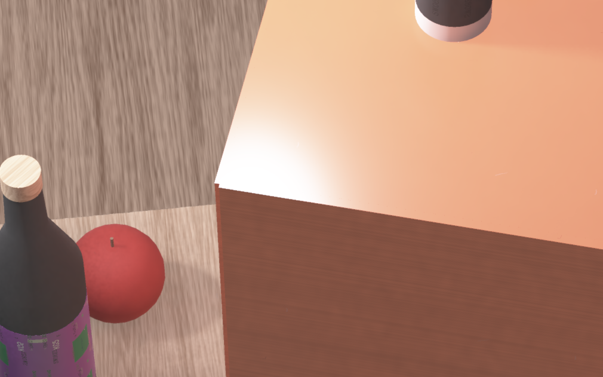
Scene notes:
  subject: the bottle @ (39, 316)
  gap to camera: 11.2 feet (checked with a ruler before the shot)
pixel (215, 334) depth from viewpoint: 12.1 feet.
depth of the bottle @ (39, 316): 11.2 feet.
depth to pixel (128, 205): 17.1 feet.
